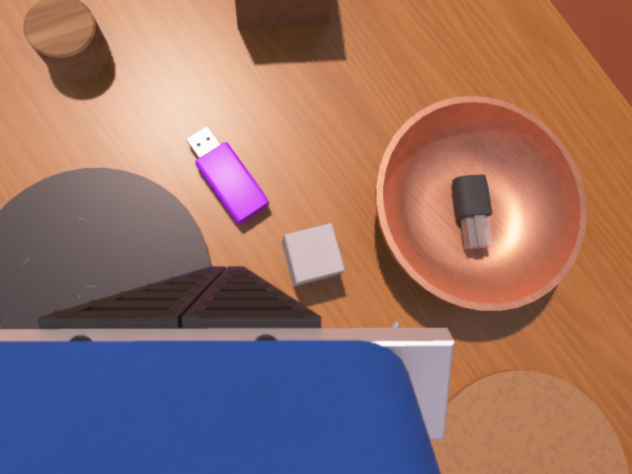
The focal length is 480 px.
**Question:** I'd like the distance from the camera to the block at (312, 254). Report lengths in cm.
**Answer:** approximately 21 centimeters

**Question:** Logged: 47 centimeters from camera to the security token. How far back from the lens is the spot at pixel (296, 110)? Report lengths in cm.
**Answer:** approximately 24.4 centimeters

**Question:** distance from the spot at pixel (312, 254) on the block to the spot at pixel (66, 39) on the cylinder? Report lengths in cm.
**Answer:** approximately 14.5 centimeters

